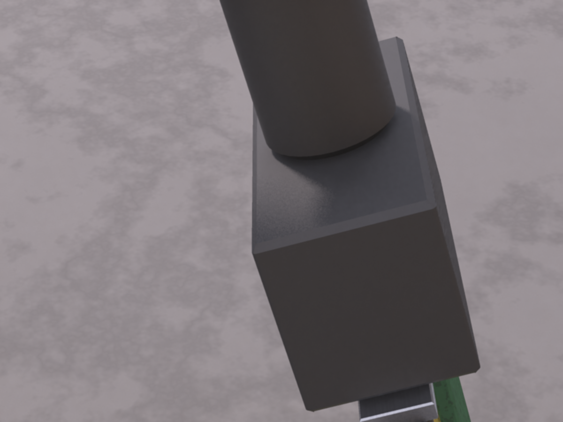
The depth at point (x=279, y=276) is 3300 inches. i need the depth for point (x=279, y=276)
It looks closer to 17.3 inches, so I'd double-check that 3300 inches.
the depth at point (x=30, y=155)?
33.4 inches.
